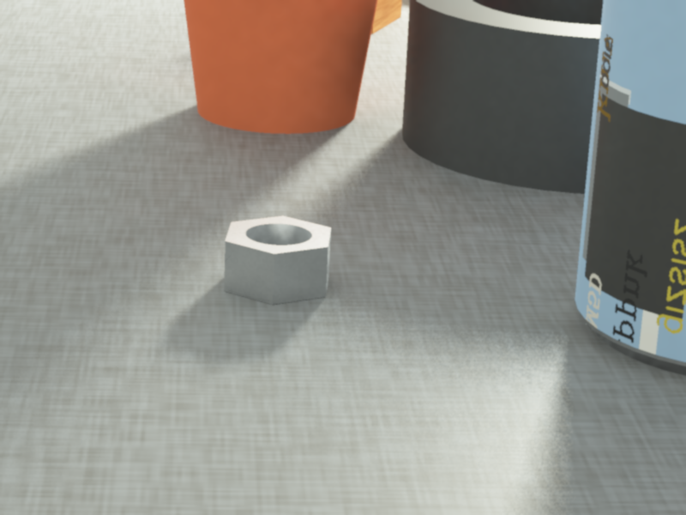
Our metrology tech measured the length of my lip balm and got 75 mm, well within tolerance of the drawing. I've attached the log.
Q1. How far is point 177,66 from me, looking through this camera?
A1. roughly 666 mm

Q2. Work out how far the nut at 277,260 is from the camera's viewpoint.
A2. roughly 434 mm

